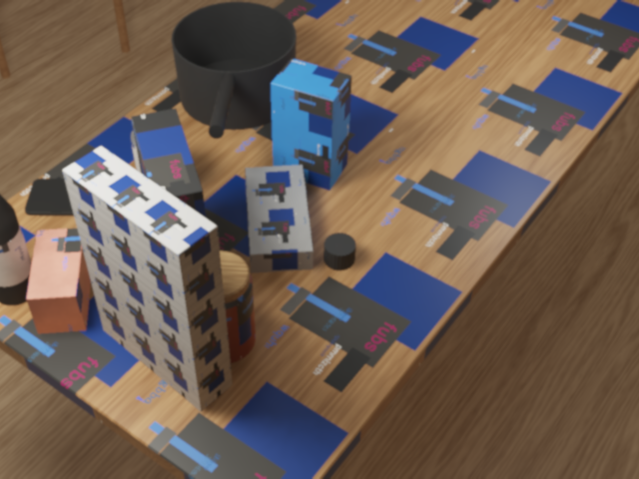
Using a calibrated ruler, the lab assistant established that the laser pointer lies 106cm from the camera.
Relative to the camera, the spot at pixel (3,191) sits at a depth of 239cm.
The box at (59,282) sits 112cm from the camera.
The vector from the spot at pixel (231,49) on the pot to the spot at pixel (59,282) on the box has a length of 61cm.
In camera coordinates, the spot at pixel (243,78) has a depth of 137cm.
